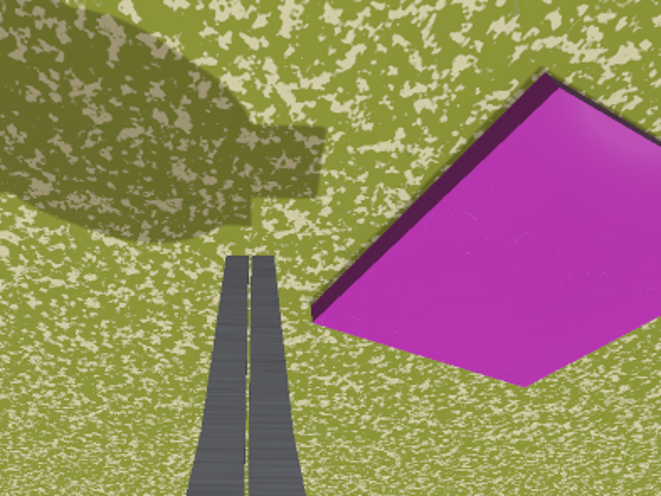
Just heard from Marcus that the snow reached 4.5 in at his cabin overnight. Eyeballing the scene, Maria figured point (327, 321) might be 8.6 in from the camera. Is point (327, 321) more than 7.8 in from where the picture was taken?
no
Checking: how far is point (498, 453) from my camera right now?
11.2 in
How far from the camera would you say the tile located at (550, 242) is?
5.7 in
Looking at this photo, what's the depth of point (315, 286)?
6.3 in
